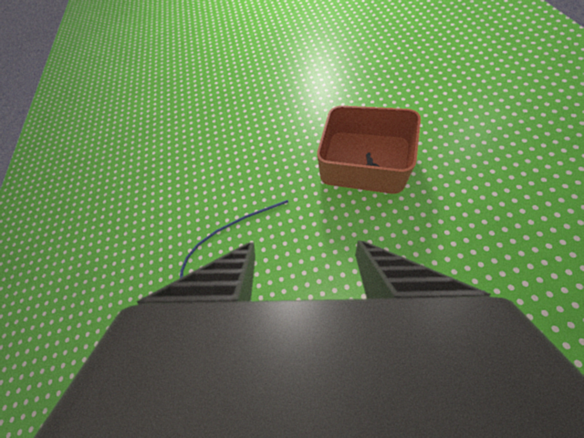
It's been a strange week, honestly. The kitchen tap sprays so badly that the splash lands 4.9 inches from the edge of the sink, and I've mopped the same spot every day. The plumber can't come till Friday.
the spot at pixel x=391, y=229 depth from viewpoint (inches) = 12.1
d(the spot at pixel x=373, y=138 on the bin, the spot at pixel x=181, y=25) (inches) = 23.8
